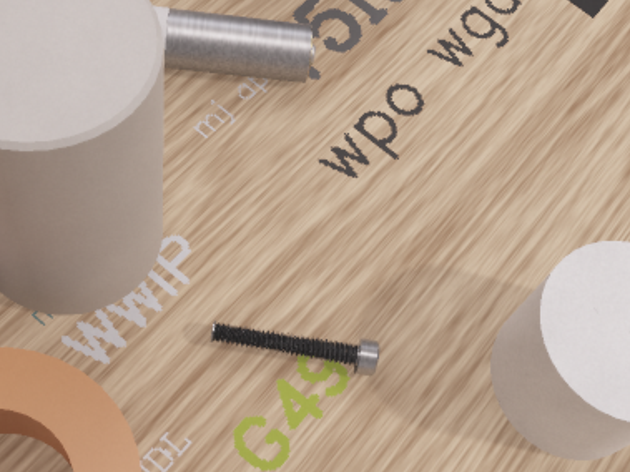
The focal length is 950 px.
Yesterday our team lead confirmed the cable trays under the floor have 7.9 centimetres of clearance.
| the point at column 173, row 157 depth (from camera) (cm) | 22.5 |
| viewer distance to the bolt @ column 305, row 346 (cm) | 20.5 |
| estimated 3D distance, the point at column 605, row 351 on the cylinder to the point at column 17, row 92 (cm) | 11.7 |
